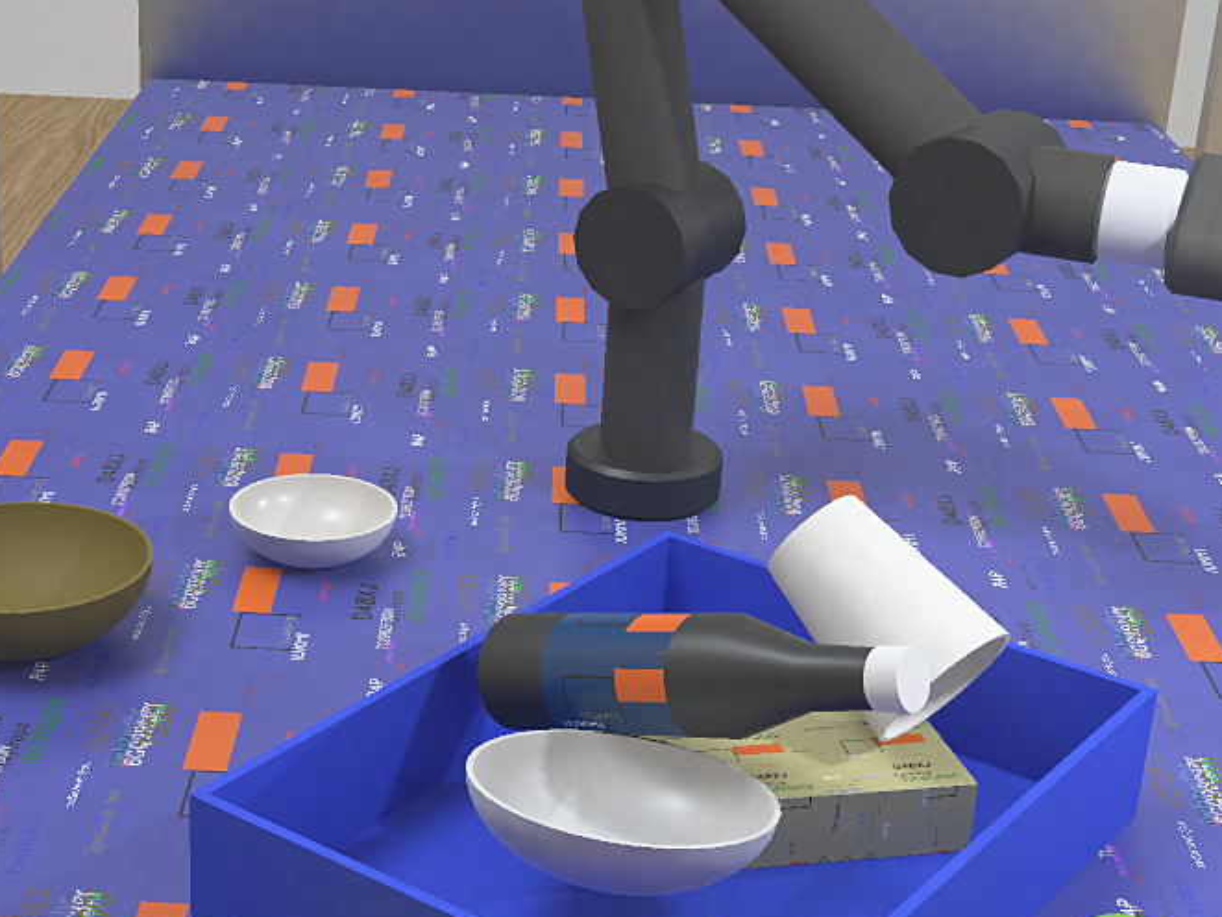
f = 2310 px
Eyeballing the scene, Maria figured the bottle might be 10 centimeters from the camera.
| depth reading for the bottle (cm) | 108 |
